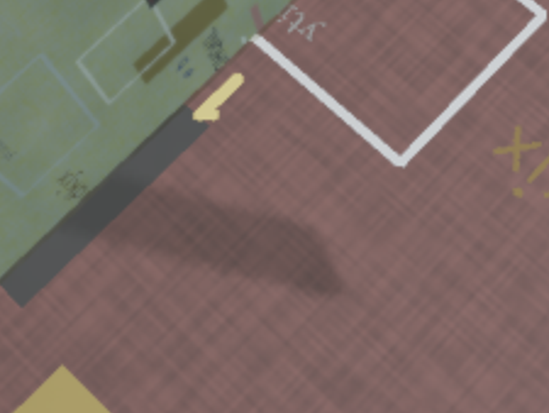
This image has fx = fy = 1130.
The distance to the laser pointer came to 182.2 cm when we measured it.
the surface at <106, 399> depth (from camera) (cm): 20.6
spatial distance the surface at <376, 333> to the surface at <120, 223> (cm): 5.2
